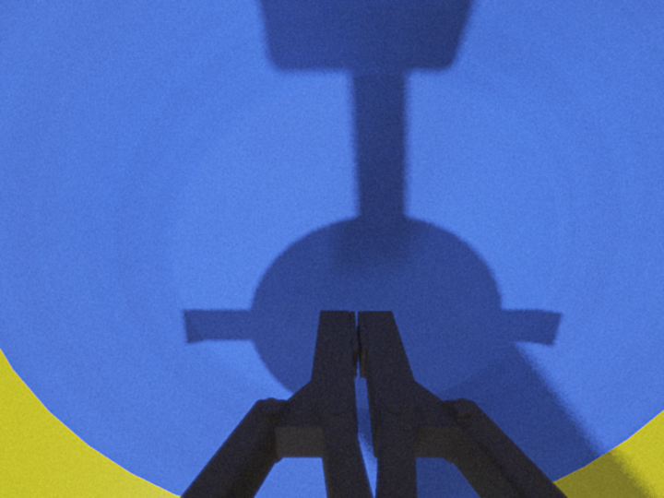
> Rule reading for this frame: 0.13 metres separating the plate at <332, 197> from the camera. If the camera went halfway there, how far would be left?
0.065 metres
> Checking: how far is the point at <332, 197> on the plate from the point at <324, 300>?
0.04 metres
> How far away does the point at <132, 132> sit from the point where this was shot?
0.112 metres
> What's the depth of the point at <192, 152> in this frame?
0.121 metres
